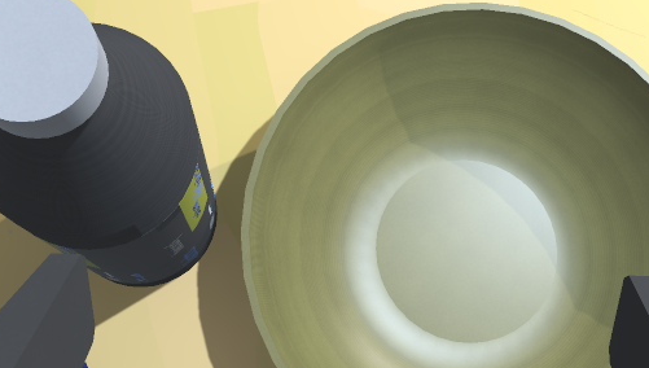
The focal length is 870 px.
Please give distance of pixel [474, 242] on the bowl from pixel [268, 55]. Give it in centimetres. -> Pixel [474, 242] on the bowl and pixel [268, 55] are 12.2 centimeters apart.
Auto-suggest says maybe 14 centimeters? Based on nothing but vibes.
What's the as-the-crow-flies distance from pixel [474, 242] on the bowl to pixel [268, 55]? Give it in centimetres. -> Pixel [474, 242] on the bowl and pixel [268, 55] are 12.2 centimeters apart.
